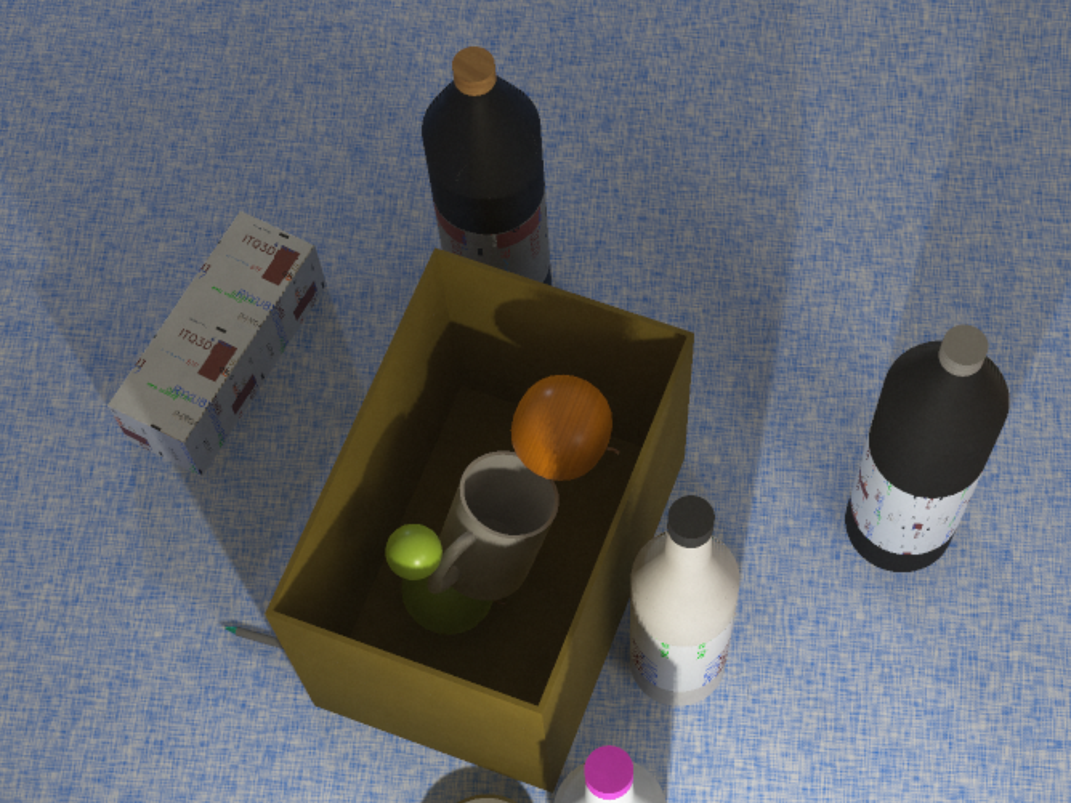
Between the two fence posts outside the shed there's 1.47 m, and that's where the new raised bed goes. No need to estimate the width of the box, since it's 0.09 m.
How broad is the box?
0.09 m

